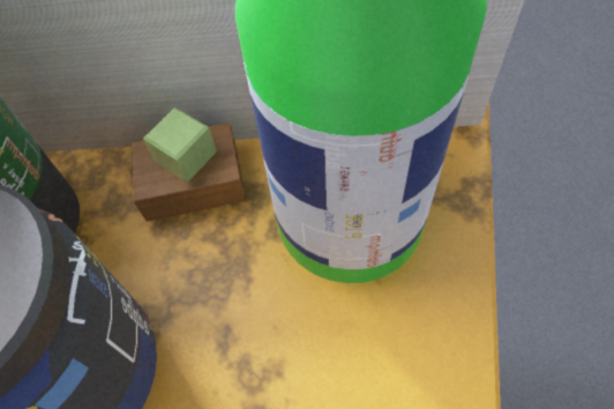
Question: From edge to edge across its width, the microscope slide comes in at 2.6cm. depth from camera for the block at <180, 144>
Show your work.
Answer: Real size ≈ 2.5 cm
Edges: (160, 122), (202, 165)
Apparent size = √((202 − 160)² + (165 − 122)²) = 60 px
Focal length ≈ 540 px
Distance from the camera = focal length × real size / apparent size = 540 × 2.5 / 60 = 22.5 cm
